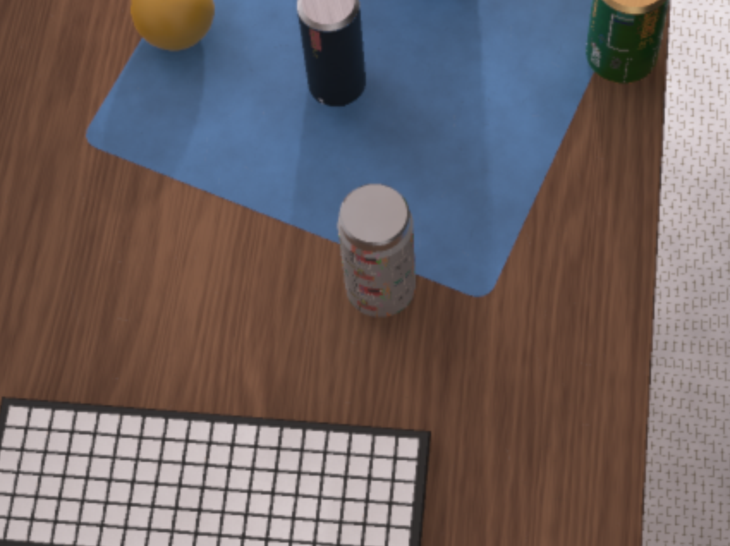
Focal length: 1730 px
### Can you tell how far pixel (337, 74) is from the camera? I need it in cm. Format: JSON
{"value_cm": 151}

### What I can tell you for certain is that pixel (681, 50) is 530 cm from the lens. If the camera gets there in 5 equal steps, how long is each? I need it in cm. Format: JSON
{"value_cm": 106}

